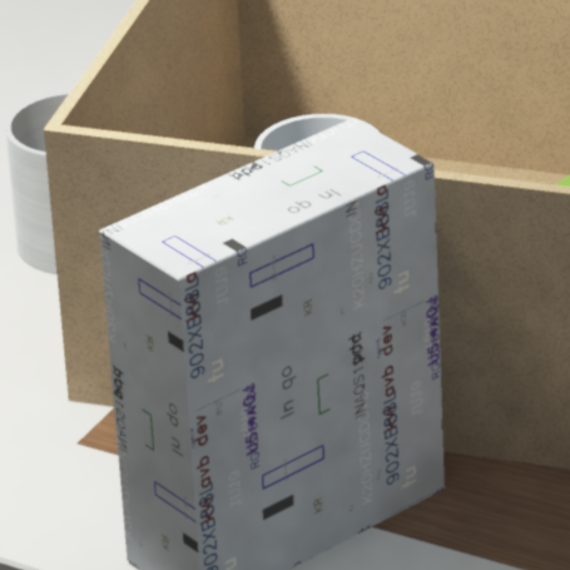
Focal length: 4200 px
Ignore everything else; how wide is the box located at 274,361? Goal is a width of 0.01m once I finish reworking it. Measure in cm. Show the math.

Distance ≈ 213.0 cm
Opposite edges: (111, 380), (438, 352)
Size in the image = √((438 - 111)² + (380 - 352)²) = 328 px
Real size = distance · size in the image / focal length = 213.0 · 328 / 4200 = 16.6 cm
